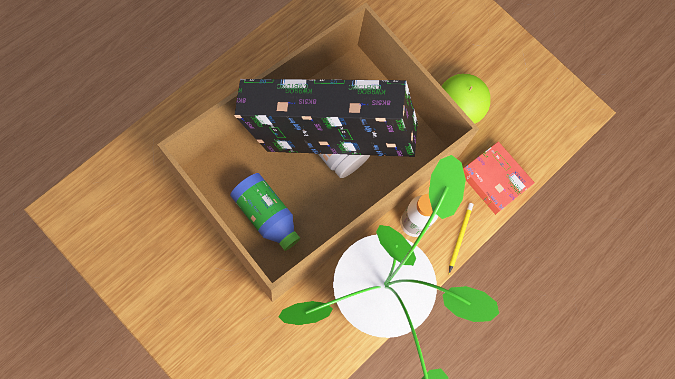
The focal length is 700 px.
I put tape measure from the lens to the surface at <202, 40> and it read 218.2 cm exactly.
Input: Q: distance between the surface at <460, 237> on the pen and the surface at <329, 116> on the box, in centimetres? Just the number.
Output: 31.9
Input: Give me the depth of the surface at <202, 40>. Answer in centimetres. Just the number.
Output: 218.2
